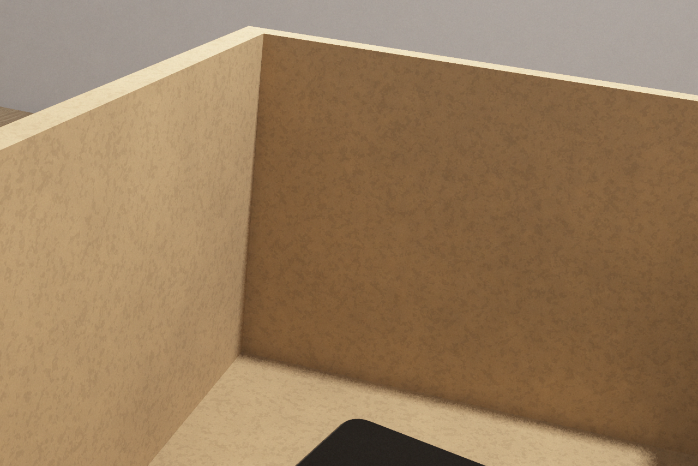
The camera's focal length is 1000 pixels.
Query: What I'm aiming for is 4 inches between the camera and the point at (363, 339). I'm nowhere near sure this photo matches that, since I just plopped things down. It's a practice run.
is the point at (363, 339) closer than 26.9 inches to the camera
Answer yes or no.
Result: Yes.
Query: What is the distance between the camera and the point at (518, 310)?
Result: Roughly 18.6 inches from the viewpoint.
